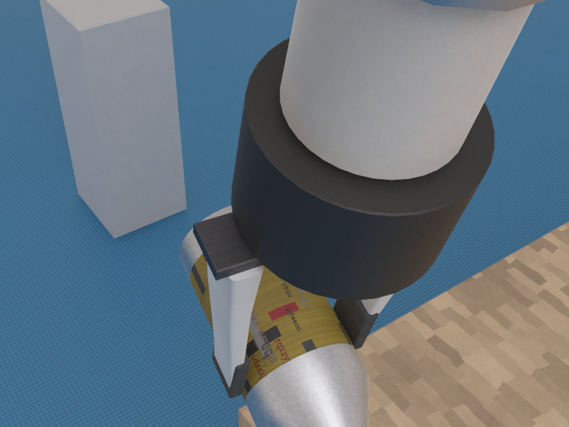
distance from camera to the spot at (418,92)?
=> That's 18.3 centimeters.
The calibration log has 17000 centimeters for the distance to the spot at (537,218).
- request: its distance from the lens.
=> About 203.5 centimeters, going by the photo. Is 17000 centimeters a typo?
